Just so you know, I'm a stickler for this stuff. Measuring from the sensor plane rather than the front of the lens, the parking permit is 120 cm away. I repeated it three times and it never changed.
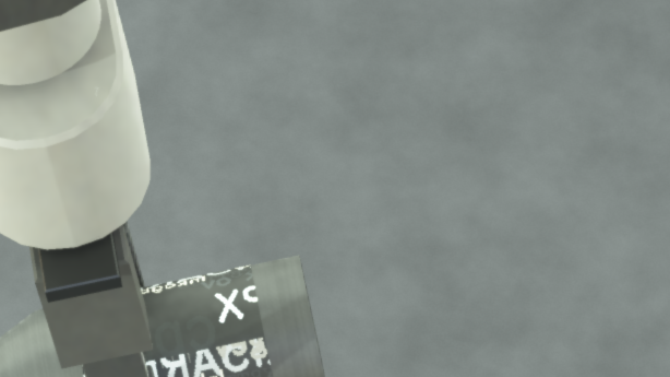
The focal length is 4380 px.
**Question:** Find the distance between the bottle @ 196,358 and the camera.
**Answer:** 131 cm

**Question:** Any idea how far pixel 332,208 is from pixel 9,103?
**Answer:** 146 cm

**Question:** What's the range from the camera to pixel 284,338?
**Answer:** 131 cm

